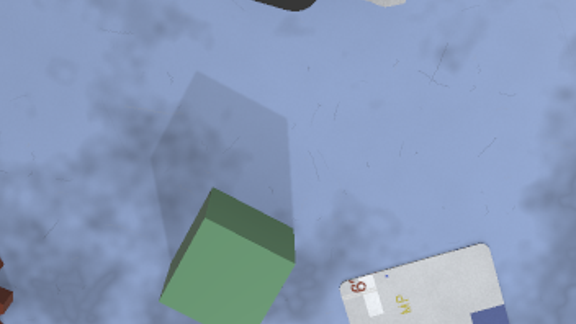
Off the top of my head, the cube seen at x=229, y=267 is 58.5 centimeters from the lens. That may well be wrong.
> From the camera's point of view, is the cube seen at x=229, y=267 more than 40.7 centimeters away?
Nope
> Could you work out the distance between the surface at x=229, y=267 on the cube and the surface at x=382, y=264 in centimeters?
Approximately 6.2 centimeters
